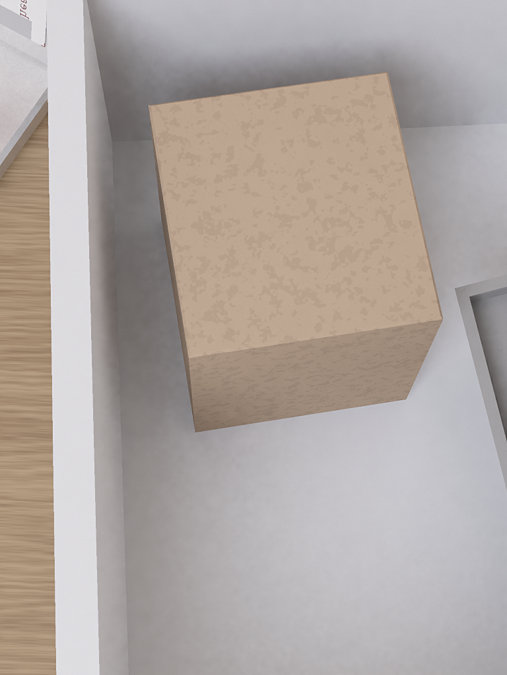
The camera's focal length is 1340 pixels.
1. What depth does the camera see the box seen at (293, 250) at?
0.424 m
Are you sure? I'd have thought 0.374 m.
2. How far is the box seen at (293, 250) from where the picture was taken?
0.424 m
